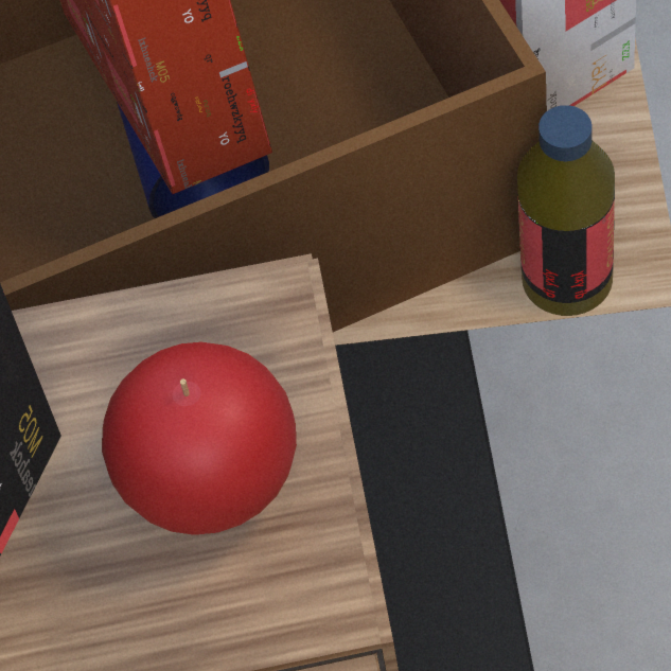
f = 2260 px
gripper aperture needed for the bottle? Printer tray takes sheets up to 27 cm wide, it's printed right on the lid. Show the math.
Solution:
Distance ≈ 131.8 cm
Edges: (518, 210), (614, 210)
Span in the image = 614 − 518 = 96 px
Physical span = distance × span in the image ÷ focal length = 131.8 × 96 ÷ 2260 = 5.6 cm
